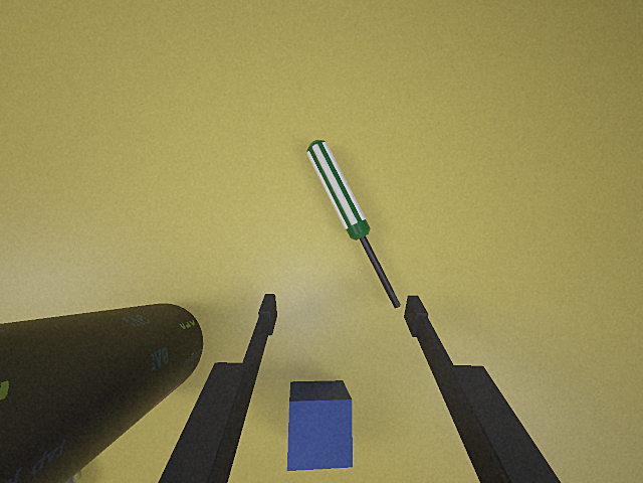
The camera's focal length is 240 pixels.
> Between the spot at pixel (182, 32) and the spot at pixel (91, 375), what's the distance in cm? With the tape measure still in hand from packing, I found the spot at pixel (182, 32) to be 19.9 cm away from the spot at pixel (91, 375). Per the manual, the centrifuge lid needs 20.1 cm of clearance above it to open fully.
19.9
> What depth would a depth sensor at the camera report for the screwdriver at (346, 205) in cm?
13.4
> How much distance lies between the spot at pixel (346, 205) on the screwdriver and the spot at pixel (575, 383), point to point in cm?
17.1
